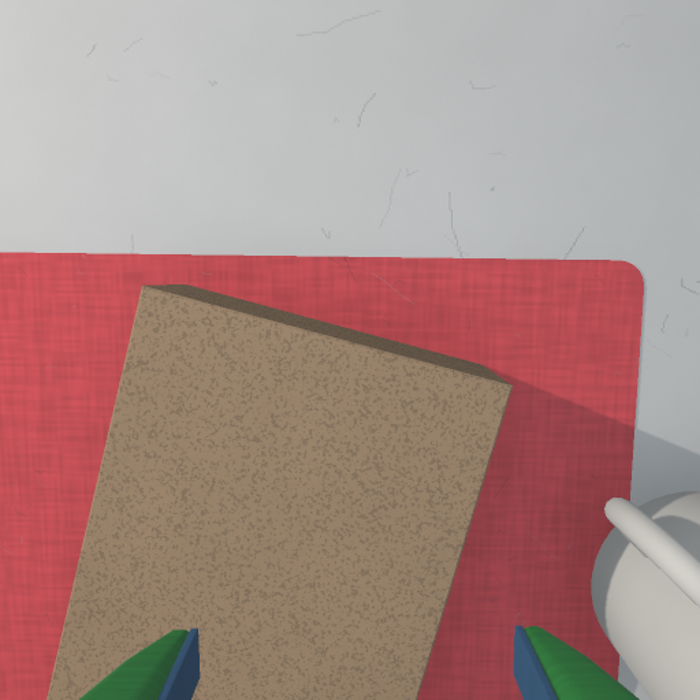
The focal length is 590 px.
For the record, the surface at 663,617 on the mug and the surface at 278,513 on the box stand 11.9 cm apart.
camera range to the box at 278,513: 17.5 cm
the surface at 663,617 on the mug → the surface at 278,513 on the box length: 11.9 cm
